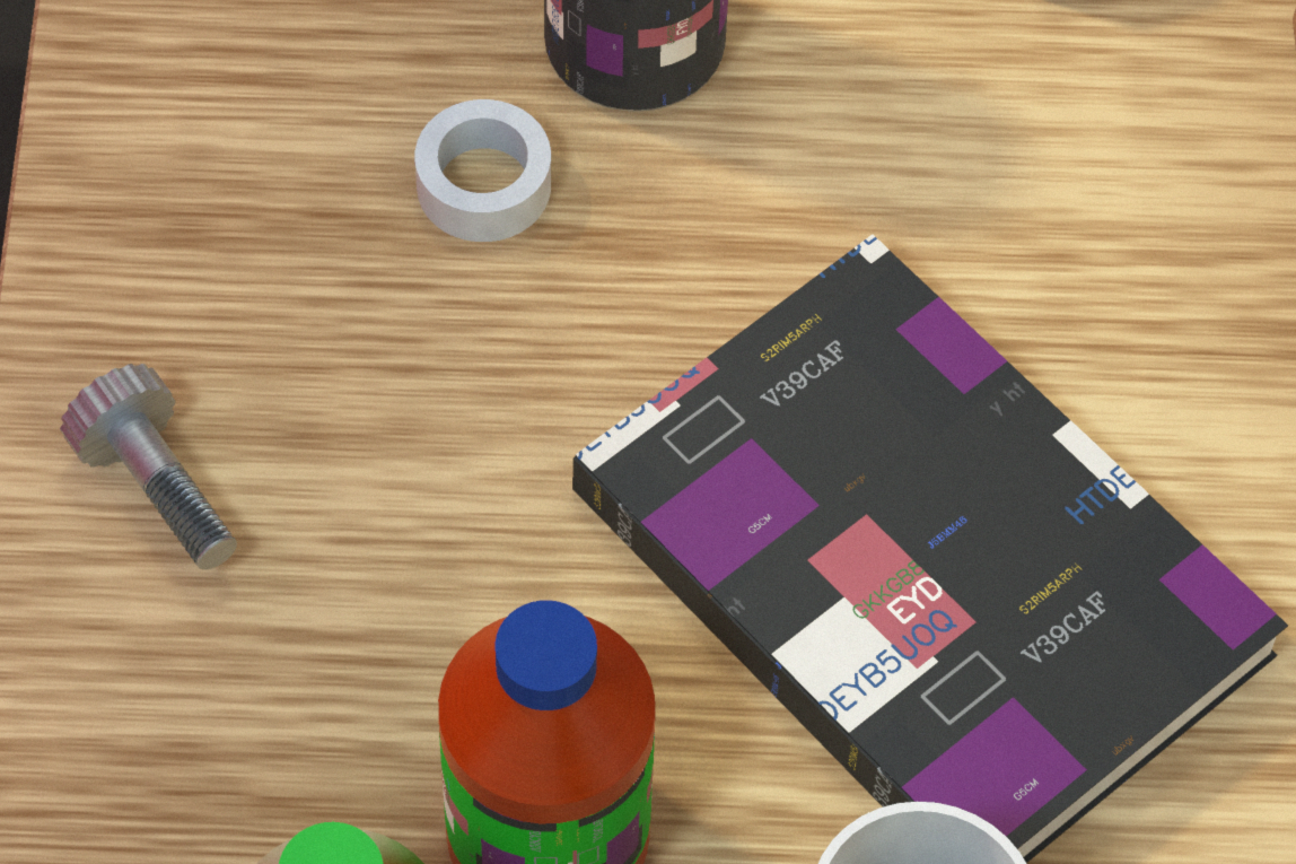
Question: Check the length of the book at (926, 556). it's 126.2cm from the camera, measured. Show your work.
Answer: Depth = 126.2 cm (from the question)
Edge pixels: (724, 346), (1138, 770)
Apparent size = sqrt((1138 - 724)^2 + (770 - 346)^2) = 593 px
Focal length: about 3790 px
True size = depth * apparent size / focal length = 126.2 * 593 / 3790 = 19.7 cm
